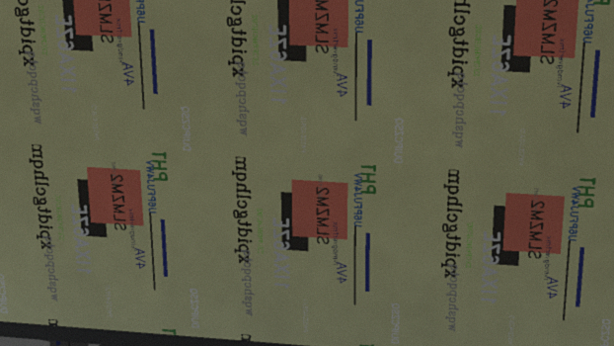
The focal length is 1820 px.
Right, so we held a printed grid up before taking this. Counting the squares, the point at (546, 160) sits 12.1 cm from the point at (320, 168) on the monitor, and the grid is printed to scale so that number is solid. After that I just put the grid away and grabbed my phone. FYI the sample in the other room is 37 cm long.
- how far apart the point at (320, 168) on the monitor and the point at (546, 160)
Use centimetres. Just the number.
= 12.1
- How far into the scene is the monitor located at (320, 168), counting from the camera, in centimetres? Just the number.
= 99.2
